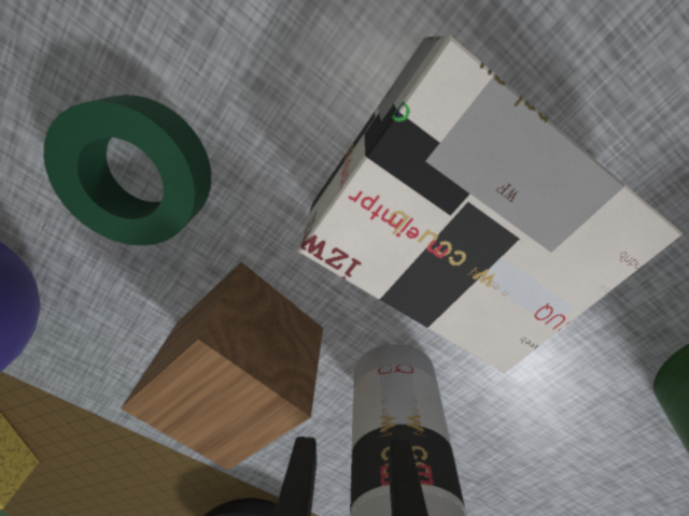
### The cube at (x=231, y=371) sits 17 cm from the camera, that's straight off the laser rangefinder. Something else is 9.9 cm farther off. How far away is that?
26.9 cm

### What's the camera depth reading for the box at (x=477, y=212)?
14 cm

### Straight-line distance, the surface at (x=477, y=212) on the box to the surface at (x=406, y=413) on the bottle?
11.5 cm

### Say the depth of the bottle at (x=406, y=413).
19.9 cm

